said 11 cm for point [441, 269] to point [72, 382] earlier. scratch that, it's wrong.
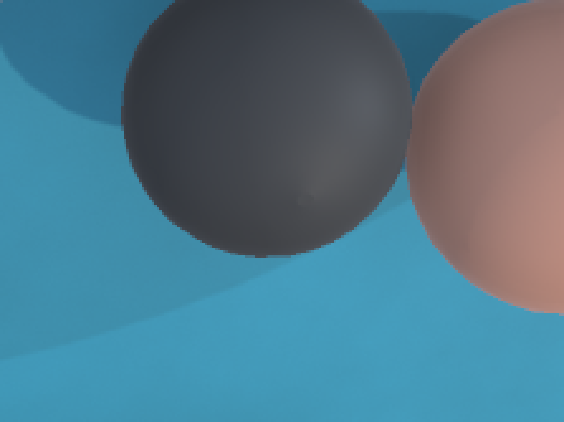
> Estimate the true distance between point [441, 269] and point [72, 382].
9.8 cm or so.
